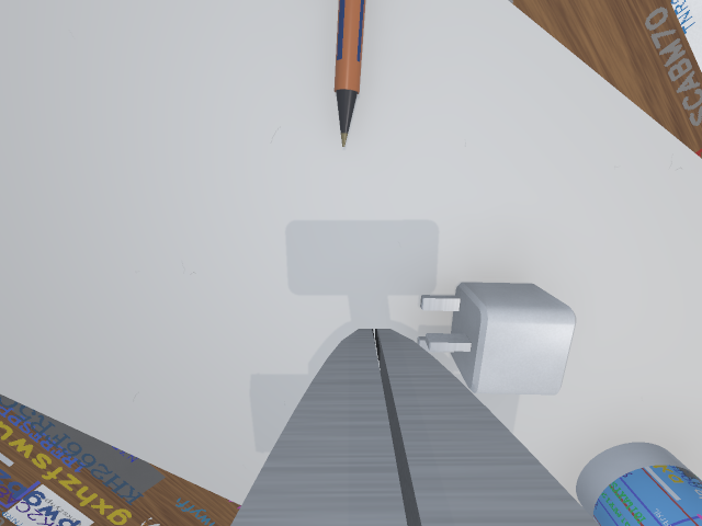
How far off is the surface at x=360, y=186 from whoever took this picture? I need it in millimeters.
147 mm.
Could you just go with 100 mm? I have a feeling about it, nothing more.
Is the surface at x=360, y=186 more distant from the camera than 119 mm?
Yep.
